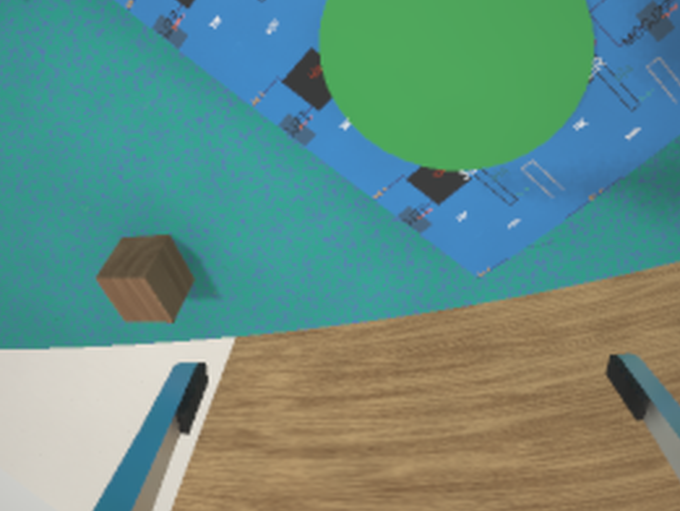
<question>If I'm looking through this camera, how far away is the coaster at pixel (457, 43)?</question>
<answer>16.8 cm.</answer>
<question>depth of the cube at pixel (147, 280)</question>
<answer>26.4 cm.</answer>
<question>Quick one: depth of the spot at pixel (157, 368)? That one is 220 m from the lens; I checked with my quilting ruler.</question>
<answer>Roughly 222 cm. The 220 m figure must have the wrong number or unit.</answer>
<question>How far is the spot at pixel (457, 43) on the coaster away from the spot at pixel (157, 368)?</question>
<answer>225.2 cm.</answer>
